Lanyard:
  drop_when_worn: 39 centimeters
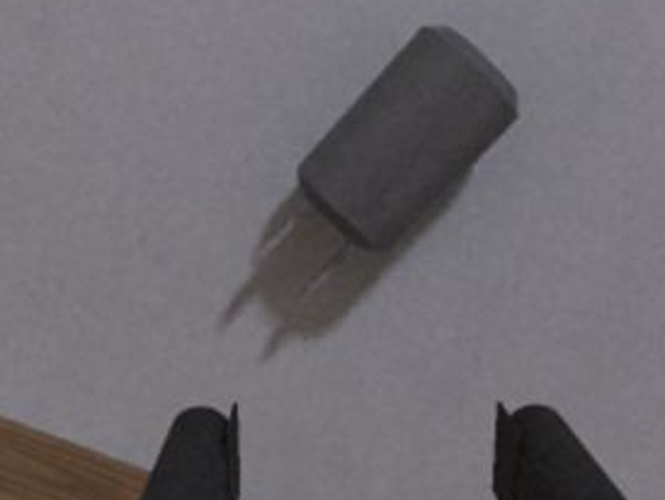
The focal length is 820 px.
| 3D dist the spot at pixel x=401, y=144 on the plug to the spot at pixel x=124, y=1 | 7 centimeters |
